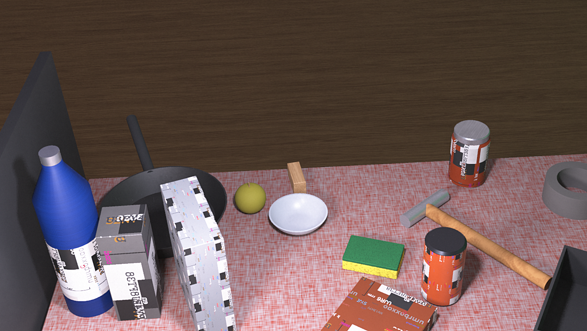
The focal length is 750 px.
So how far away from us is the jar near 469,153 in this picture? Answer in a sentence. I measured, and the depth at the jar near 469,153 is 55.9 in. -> The jar near 469,153 has a depth from the camera of 55.9 in.
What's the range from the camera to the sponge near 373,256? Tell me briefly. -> The depth at the sponge near 373,256 is 51.2 in.
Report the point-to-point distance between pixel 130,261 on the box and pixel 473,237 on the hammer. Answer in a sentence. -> A straight line from pixel 130,261 on the box to pixel 473,237 on the hammer would be 23.4 in long.
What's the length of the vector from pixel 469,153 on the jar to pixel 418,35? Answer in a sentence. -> The straight-line distance between pixel 469,153 on the jar and pixel 418,35 is 89.4 in.
